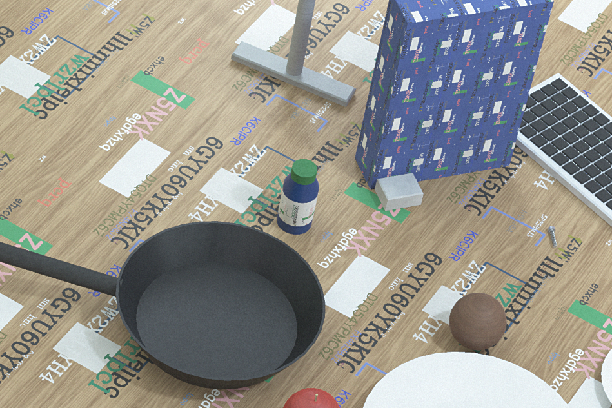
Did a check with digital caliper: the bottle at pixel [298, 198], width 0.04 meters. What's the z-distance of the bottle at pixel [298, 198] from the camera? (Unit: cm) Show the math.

Physical span ≈ 4.0 cm (your figure)
Edge pixels: (282, 193), (316, 200)
Apparent span = √((316 − 282)² + (200 − 193)²) = 35 px
Focal length ≈ 2790 px
Distance = focal length × physical span / apparent span = 2790 × 4.0 / 35 = 318.9 cm
